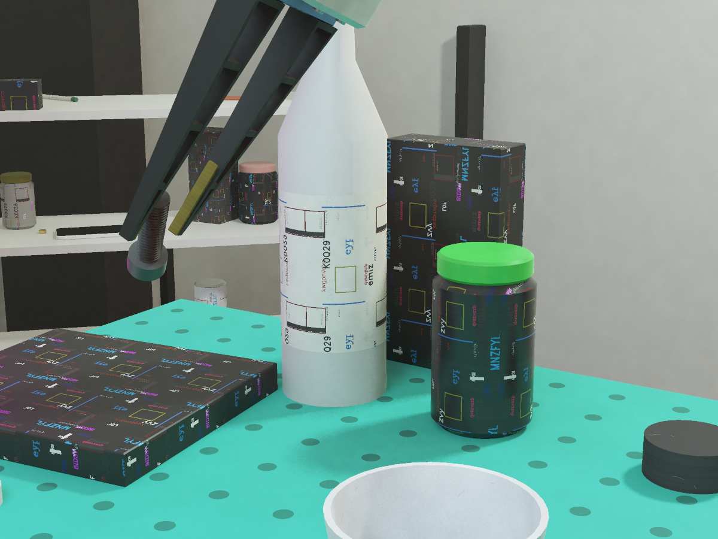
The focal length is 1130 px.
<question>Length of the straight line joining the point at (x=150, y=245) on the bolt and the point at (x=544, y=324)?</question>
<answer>About 296.1 cm.</answer>
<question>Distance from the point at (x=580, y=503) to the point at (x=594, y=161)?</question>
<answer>About 265.8 cm.</answer>
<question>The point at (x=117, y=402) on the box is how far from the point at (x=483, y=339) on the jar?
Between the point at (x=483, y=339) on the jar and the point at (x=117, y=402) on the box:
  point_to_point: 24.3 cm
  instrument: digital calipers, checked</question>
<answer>24.3 cm.</answer>
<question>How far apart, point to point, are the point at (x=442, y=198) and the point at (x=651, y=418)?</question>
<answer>About 21.6 cm.</answer>
